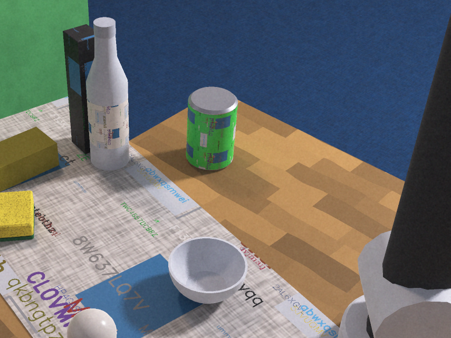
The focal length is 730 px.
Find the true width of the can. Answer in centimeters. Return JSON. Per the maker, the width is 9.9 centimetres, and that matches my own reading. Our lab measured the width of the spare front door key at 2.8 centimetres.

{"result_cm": 9.9}

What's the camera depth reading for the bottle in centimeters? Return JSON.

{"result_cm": 141.9}

